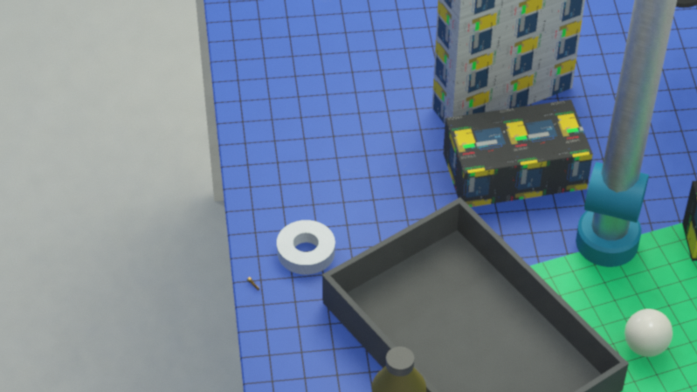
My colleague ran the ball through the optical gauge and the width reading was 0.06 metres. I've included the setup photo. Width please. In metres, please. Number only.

0.06

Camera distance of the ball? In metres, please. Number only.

2.22

